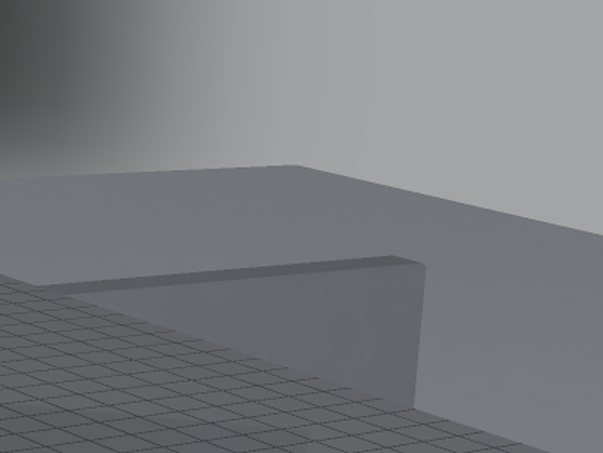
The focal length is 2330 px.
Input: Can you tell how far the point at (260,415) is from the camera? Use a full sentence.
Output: Seen from the camera, the point at (260,415) lies at a depth of 0.808 m.
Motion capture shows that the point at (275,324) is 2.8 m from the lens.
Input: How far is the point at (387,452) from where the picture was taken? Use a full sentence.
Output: The camera sees the point at (387,452) at a depth of 0.779 m.
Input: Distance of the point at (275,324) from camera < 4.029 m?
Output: Yes.
